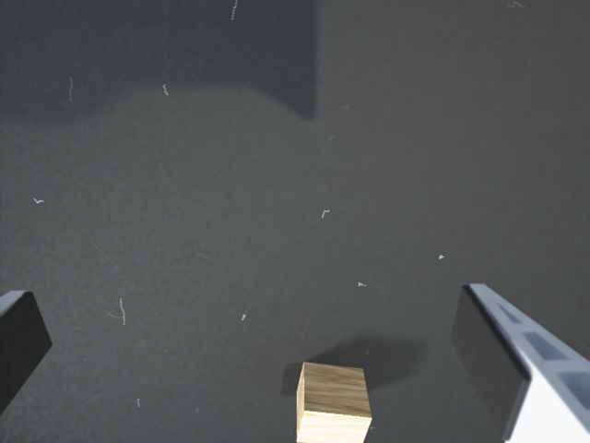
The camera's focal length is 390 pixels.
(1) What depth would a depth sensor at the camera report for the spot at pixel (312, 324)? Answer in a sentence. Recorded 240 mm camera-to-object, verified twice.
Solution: The distance from the camera to the spot at pixel (312, 324) is 240 mm.
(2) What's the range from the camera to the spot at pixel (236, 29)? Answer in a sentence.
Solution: The camera is separated from the spot at pixel (236, 29) by 165 mm.
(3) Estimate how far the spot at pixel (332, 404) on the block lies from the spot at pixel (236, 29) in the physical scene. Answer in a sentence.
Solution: A string stretched from the spot at pixel (332, 404) on the block to the spot at pixel (236, 29) would measure 204 mm.
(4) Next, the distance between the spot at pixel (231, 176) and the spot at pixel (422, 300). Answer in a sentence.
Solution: The 3D distance between the spot at pixel (231, 176) and the spot at pixel (422, 300) comes to 131 mm.
